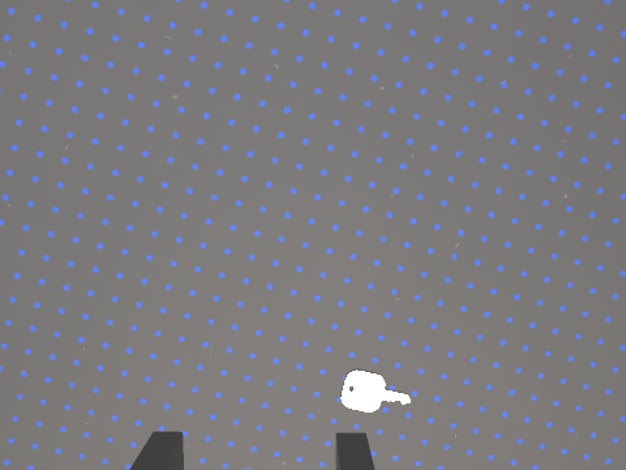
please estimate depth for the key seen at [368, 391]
approx. 30.9cm
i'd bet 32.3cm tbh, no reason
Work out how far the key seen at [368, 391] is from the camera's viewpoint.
approx. 30.9cm
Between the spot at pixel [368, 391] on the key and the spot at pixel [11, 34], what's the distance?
approx. 32.5cm
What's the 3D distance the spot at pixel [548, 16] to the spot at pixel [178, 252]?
approx. 28.2cm
